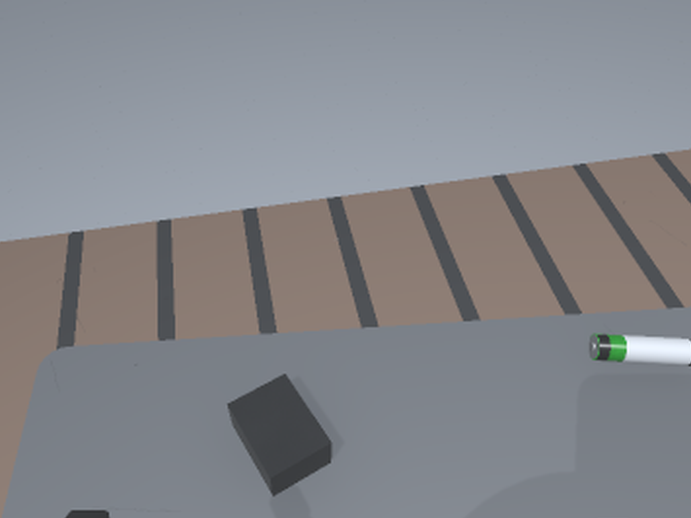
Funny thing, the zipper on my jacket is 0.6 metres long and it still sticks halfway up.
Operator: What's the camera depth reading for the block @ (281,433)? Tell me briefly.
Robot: Relative to the camera, the block @ (281,433) sits at a depth of 0.277 metres.
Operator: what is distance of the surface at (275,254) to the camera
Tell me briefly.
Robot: The distance from the camera to the surface at (275,254) is 0.382 metres.
